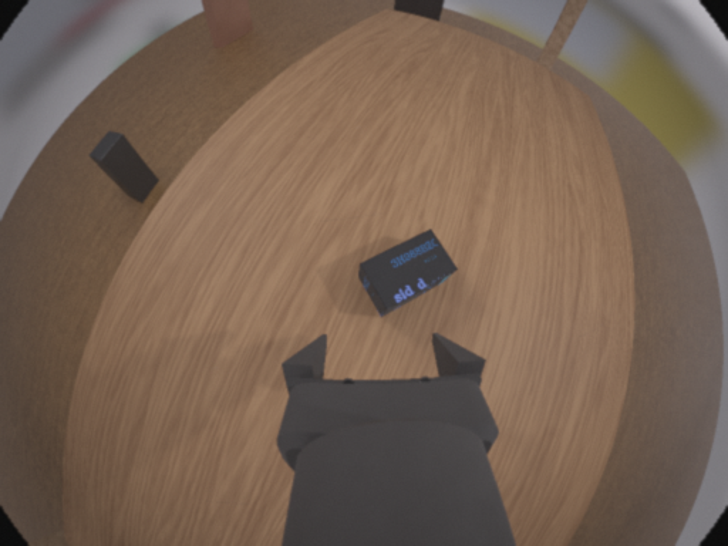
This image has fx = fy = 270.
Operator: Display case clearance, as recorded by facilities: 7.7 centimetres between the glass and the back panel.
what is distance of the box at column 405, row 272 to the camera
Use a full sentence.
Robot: Along the camera's viewing axis, the box at column 405, row 272 is 22.9 centimetres out.
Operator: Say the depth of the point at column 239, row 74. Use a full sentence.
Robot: The point at column 239, row 74 sits 145.1 centimetres from the camera.
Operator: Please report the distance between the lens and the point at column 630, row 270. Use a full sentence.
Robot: Seen from the camera, the point at column 630, row 270 lies at a depth of 29.8 centimetres.
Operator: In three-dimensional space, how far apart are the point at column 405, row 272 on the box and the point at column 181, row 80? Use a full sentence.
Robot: The vector from the point at column 405, row 272 on the box to the point at column 181, row 80 has a length of 257.2 centimetres.
